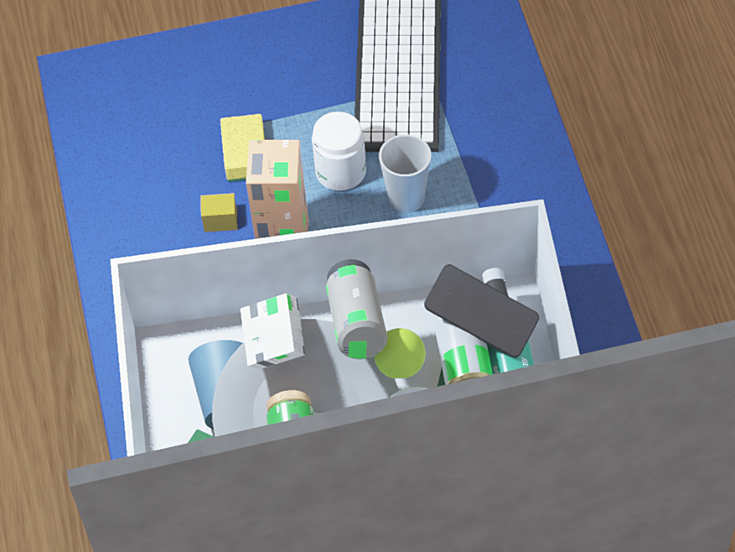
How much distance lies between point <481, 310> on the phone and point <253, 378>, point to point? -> 0.32 m
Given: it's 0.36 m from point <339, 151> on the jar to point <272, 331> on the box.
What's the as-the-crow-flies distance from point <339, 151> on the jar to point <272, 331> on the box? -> 0.36 m
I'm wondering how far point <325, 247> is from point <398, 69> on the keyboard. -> 0.45 m
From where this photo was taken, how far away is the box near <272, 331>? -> 2.59 m
